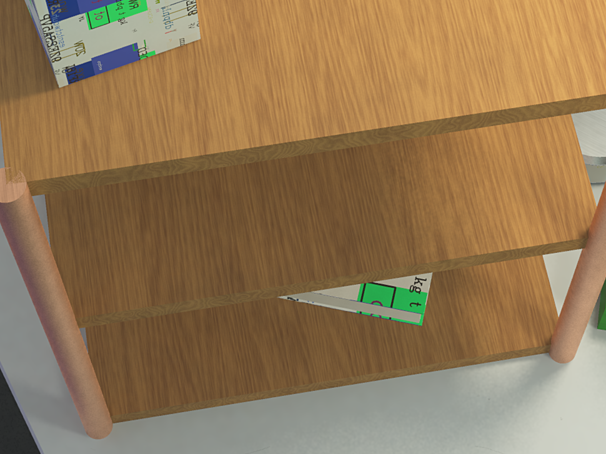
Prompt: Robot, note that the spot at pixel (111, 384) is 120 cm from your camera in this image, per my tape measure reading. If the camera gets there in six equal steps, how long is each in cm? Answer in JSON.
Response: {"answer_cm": 20}

